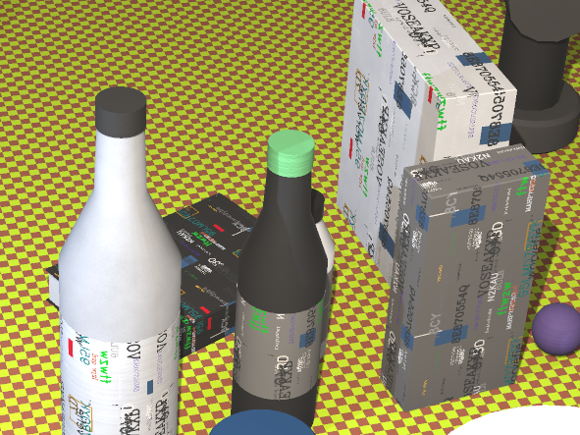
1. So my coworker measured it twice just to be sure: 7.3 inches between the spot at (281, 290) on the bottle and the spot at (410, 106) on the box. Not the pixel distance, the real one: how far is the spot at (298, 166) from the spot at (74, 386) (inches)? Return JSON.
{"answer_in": 6.9}
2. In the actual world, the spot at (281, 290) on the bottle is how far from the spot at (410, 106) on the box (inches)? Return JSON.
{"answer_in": 7.3}
